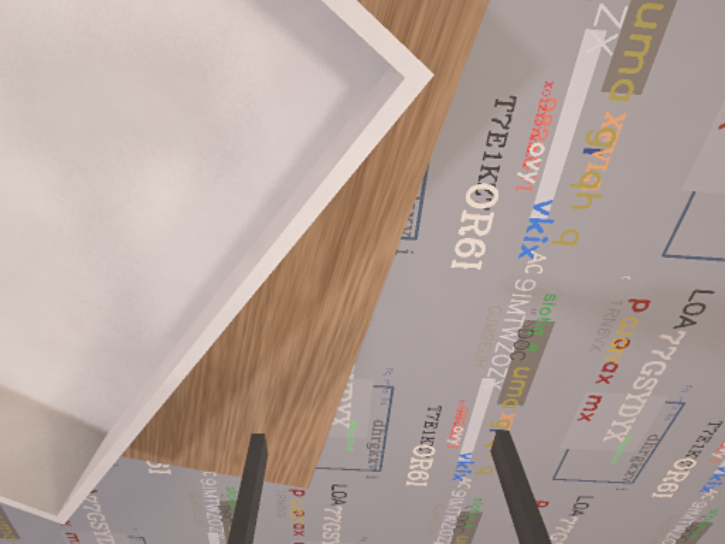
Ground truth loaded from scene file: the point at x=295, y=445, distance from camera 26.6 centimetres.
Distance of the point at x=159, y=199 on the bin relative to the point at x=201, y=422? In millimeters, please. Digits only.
141
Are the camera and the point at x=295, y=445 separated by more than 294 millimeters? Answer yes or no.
no
